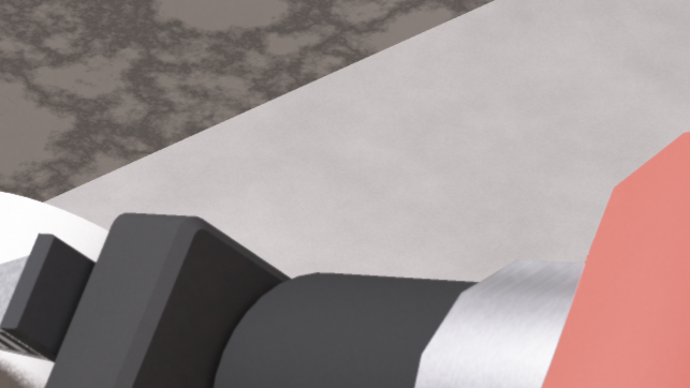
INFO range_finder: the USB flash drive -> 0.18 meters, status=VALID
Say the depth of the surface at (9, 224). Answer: 1.58 meters.
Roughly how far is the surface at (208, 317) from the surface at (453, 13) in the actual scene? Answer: 2.05 meters.
